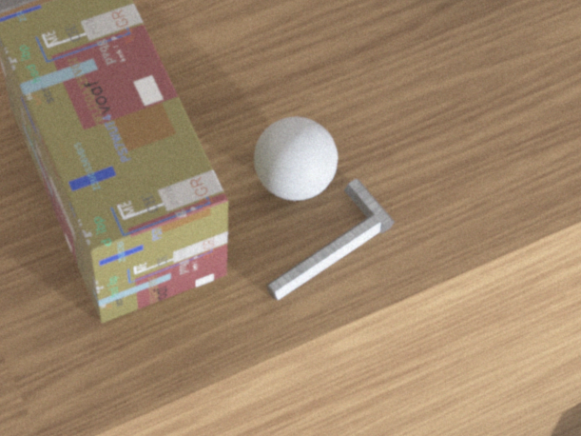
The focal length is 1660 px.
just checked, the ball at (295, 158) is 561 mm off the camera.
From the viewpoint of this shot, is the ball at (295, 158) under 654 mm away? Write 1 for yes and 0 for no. 1
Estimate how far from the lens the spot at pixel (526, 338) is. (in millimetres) 678 mm
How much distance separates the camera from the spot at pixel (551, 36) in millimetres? 620 mm
